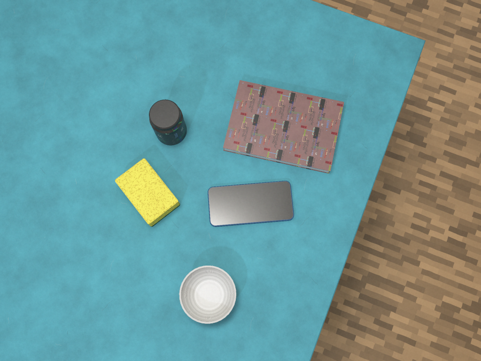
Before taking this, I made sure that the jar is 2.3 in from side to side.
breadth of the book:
5.8 in
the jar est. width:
2.3 in
